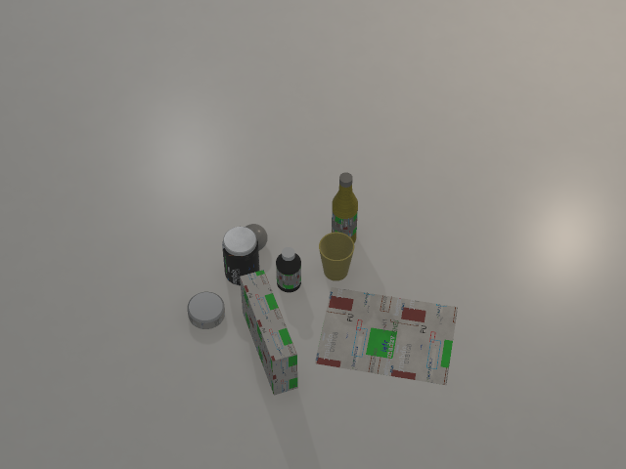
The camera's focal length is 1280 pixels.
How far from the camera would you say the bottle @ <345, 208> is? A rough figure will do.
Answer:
Looks like 2.9 metres.
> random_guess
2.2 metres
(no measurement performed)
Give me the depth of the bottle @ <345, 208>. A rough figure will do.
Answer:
Maybe 2.9 metres.
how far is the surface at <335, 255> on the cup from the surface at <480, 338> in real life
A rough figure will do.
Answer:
Around 0.4 metres, point to point.
